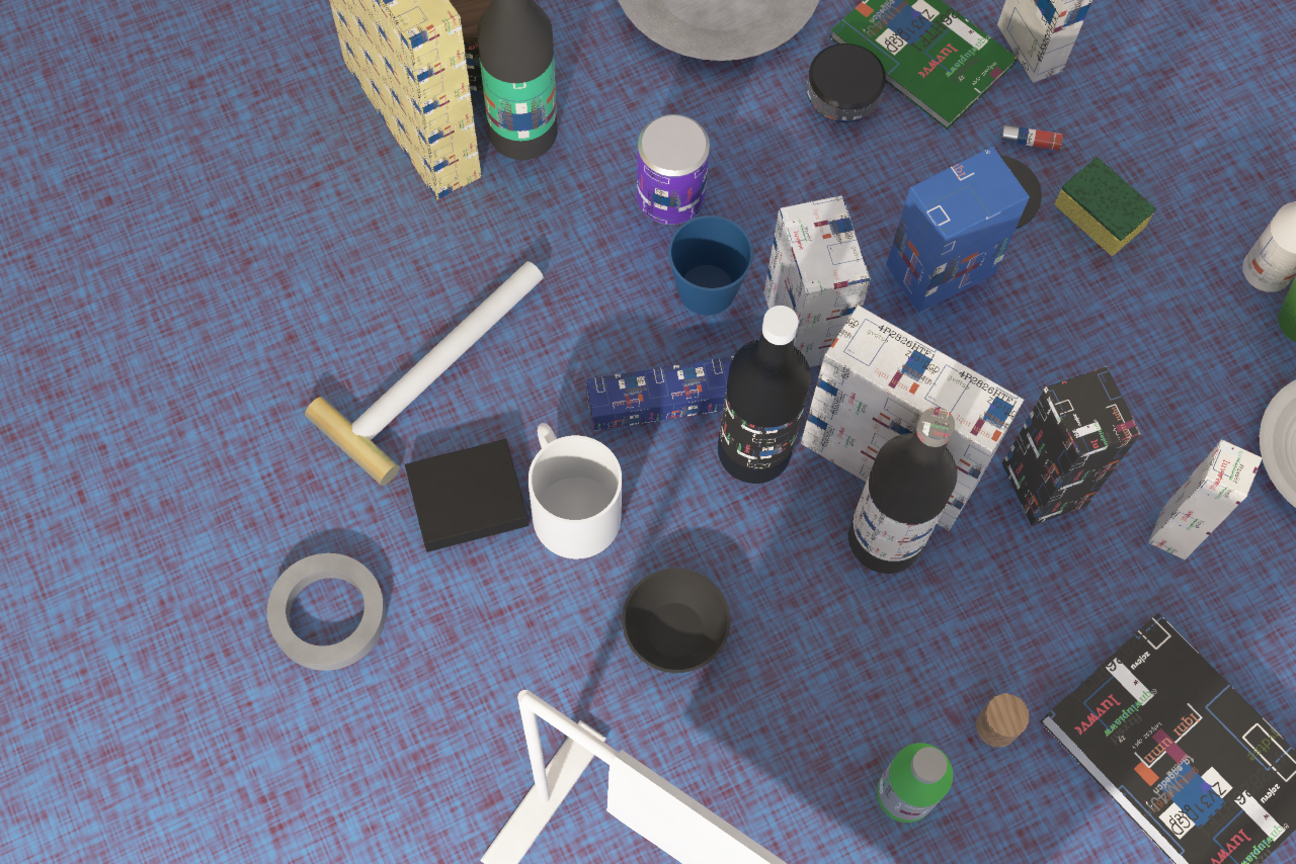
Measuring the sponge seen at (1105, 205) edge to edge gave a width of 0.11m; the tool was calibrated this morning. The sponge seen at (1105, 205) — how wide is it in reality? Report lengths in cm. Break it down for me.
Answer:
Physical size = 11.0 cm (as stated)
So the width is 11.0 cm.
